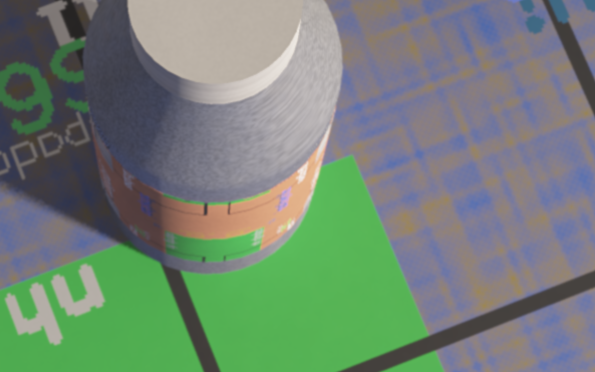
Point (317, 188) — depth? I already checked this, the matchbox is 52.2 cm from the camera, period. The distance between the lens and point (317, 188) is 48.6 cm.
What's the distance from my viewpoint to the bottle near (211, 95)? The z-distance from the camera to the bottle near (211, 95) is 36.8 cm.
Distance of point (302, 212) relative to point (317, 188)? Taking depth into account, point (317, 188) and point (302, 212) are 1.9 cm apart.
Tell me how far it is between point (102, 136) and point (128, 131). The Euclidean distance from point (102, 136) to point (128, 131) measures 1.5 cm.
